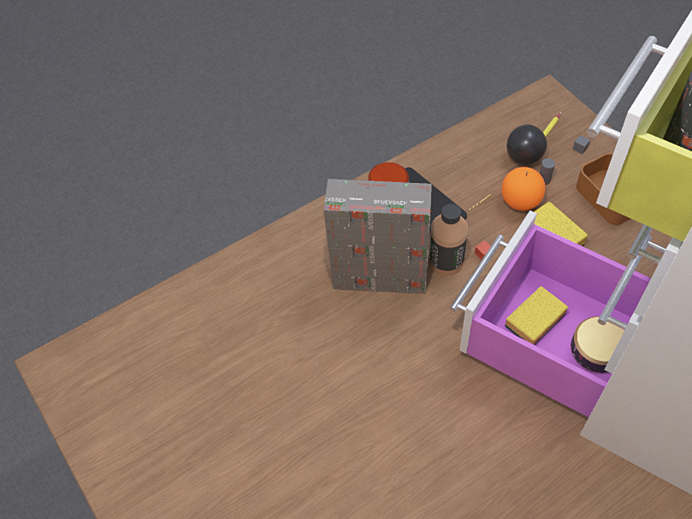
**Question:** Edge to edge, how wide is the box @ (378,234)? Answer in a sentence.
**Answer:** Width-wise, the box @ (378,234) comes in at 15.1 cm.

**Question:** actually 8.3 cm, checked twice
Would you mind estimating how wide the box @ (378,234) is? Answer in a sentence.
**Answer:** The box @ (378,234) measures 8.3 cm across.

